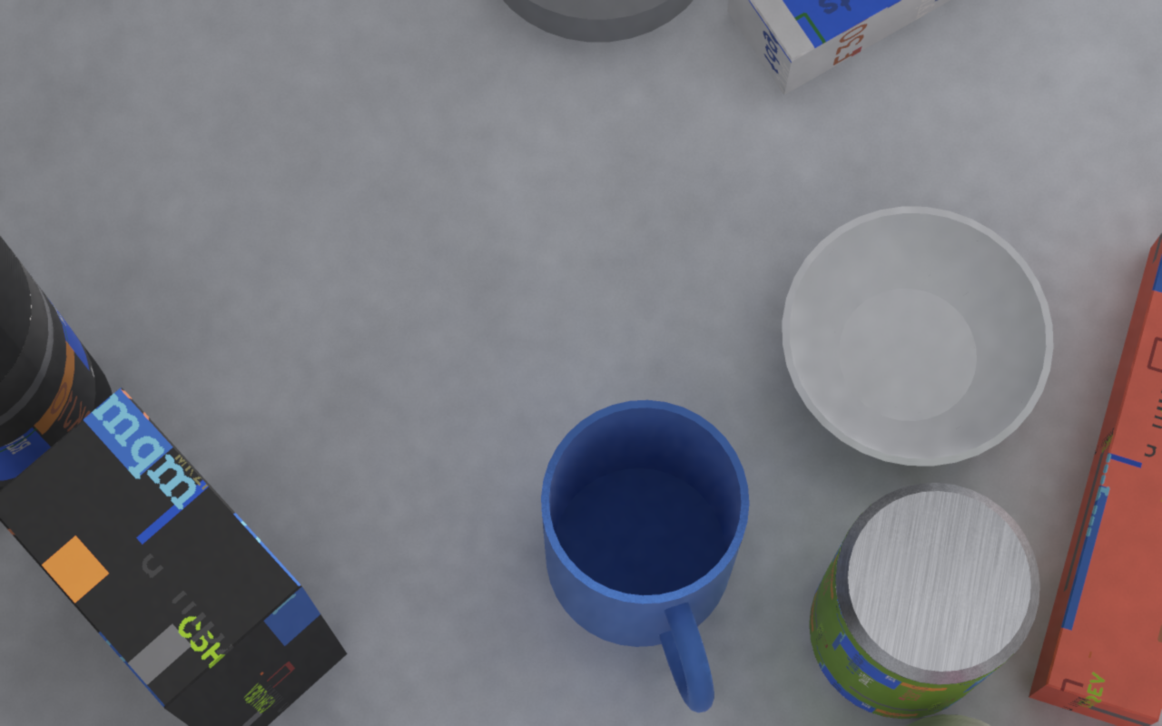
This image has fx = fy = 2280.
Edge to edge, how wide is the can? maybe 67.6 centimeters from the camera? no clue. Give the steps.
Distance ≈ 82.3 cm
Edges: (849, 529), (992, 671)
Span in the image = √((992 - 849)² + (671 - 529)²) = 202 px
Actual span = distance · span in the image / focal length = 82.3 · 202 / 2280 = 7.3 cm
